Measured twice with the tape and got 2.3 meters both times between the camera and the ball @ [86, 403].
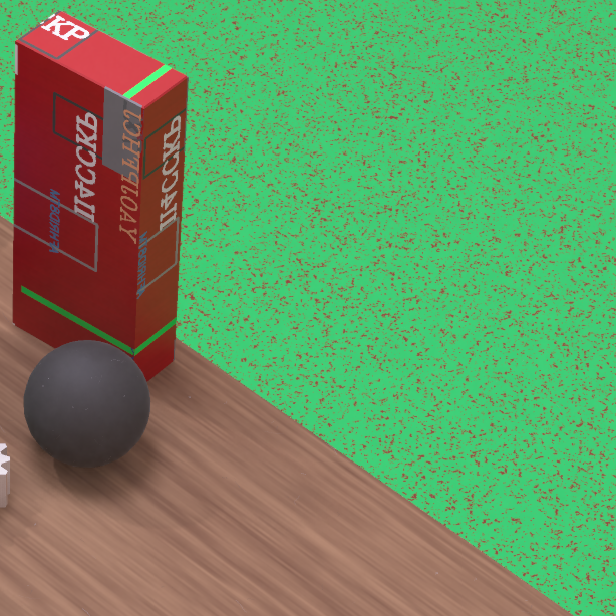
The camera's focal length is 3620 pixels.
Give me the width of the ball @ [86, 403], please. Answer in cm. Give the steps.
Depth = 230.0 cm (given)
Endpoints: (24, 403), (149, 403)
Size in pixels = 149 - 24 = 125 px
Actual size = depth * size in pixels / focal length = 230.0 * 125 / 3620 = 7.9 cm
